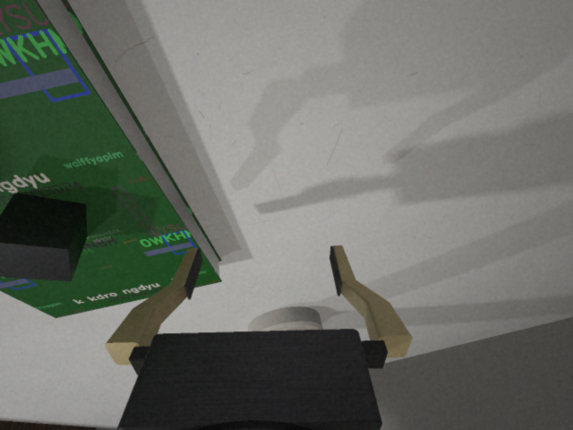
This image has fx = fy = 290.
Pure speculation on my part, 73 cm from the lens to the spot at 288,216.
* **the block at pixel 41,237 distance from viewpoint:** 13 cm
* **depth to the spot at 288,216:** 21 cm
